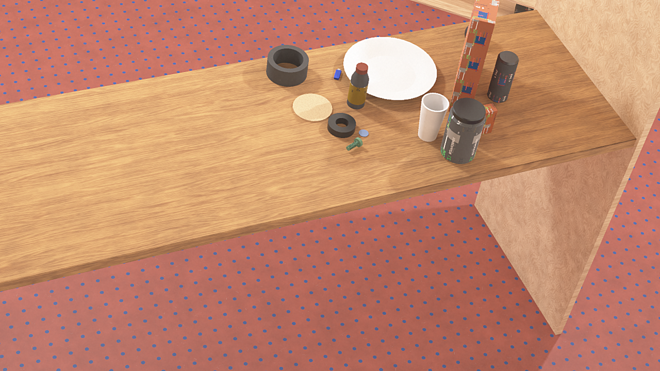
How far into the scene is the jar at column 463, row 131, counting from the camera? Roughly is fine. 2.8 m
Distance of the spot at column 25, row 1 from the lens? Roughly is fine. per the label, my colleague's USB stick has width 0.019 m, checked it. 4.3 m
